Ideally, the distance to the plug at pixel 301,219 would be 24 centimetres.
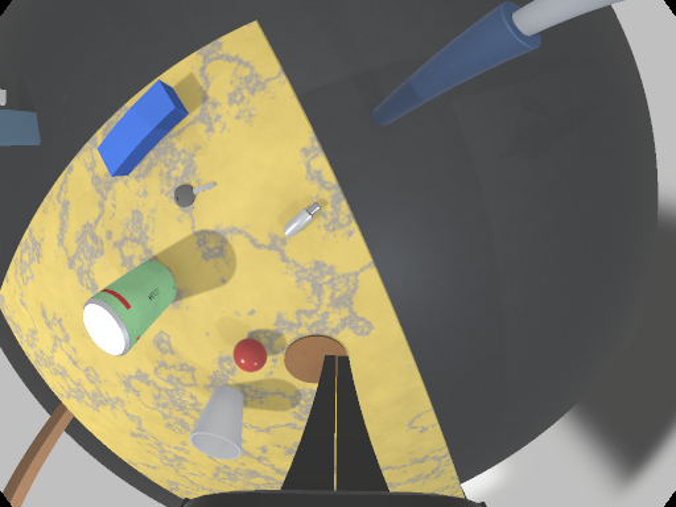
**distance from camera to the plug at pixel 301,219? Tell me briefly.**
26.7 centimetres or so.

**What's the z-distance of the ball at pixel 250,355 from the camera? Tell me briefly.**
28.1 centimetres, roughly.

